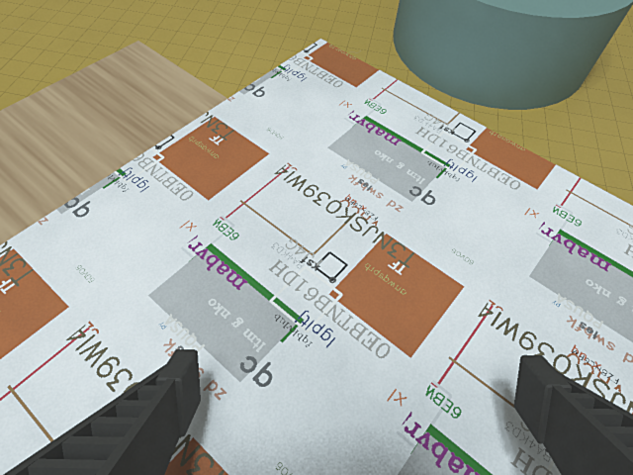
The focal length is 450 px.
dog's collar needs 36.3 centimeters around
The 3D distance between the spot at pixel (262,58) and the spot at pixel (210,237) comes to 11.6 centimeters.
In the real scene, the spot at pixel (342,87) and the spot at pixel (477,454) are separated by 17.3 centimeters, point to point.
